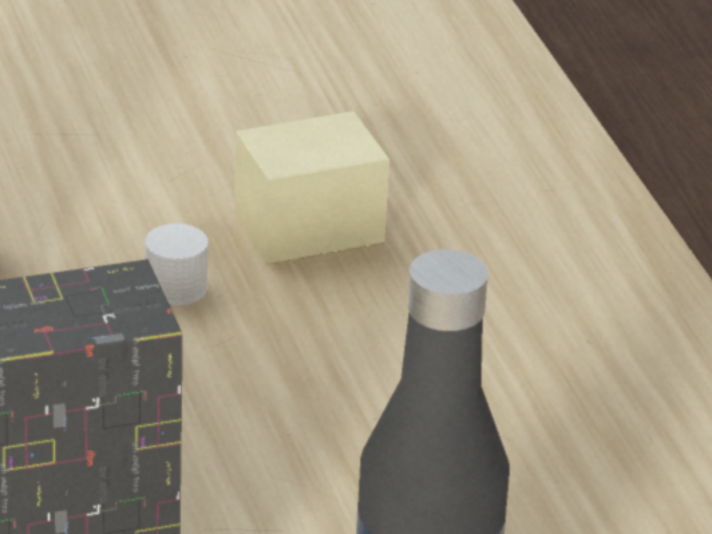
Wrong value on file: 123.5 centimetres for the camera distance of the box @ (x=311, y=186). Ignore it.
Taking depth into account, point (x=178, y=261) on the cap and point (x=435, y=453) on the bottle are 36.7 centimetres apart.
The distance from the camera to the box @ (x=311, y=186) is 156 centimetres.
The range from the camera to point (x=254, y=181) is 156.9 centimetres.
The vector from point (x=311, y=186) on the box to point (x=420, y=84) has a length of 19.3 centimetres.
